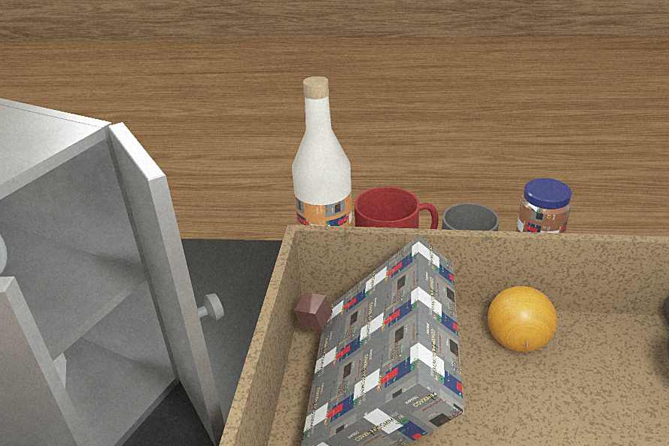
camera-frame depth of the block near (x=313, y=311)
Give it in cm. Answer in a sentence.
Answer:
The range from the camera to the block near (x=313, y=311) is 70.3 centimetres.
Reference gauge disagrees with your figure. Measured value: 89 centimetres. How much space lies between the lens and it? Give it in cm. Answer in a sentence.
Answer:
The depth of the block near (x=313, y=311) is 89 centimetres.
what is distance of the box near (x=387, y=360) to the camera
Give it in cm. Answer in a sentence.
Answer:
The box near (x=387, y=360) has a depth from the camera of 71.8 centimetres.
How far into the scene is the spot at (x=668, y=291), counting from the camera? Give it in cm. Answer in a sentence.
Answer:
The camera is separated from the spot at (x=668, y=291) by 95.5 centimetres.
